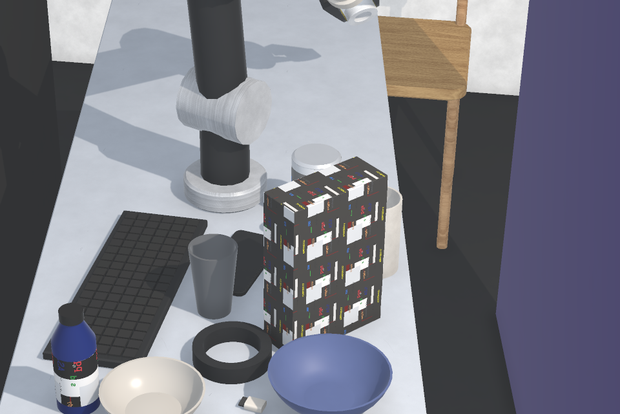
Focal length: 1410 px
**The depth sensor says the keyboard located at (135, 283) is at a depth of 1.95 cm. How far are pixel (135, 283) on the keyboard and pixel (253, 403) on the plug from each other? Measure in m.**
0.3 m.

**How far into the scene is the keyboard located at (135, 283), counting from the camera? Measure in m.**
I think there's been a mix-up: it looks like 1.95 m, not 1.95 cm.

